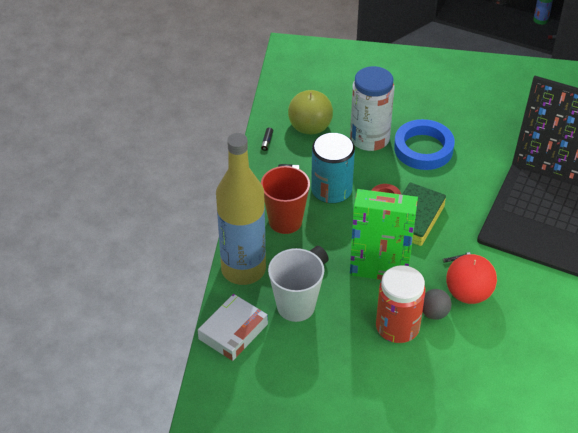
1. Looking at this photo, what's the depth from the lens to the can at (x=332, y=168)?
193 cm
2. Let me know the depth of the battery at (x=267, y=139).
209 cm
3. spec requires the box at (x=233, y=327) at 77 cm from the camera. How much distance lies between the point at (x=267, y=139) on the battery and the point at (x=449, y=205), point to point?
36 cm
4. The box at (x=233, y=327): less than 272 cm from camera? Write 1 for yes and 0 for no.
1
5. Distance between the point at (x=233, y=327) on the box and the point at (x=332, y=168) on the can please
34 cm
